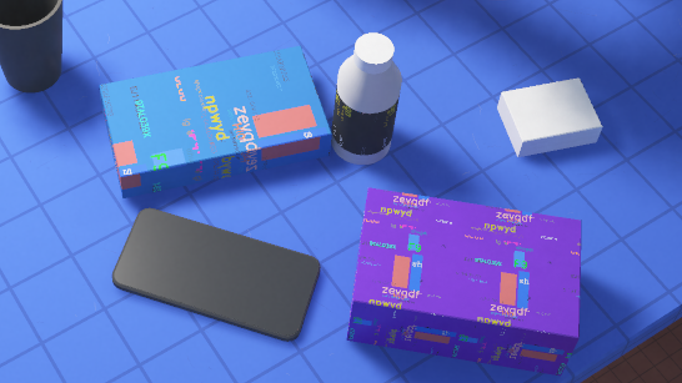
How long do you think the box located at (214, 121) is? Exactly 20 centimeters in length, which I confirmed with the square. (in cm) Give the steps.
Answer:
Real span ≈ 20.0 cm, as given
So the length is 20.0 cm.
